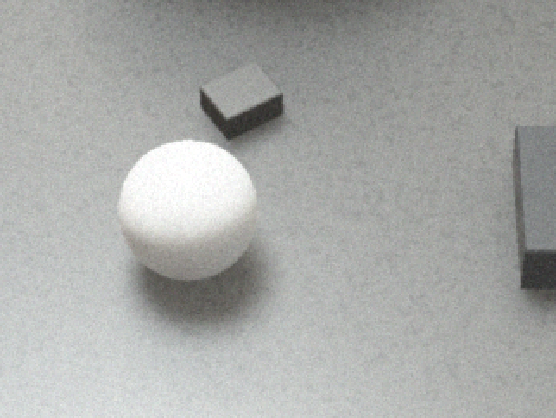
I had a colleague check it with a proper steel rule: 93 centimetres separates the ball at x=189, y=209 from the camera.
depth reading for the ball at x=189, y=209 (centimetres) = 93
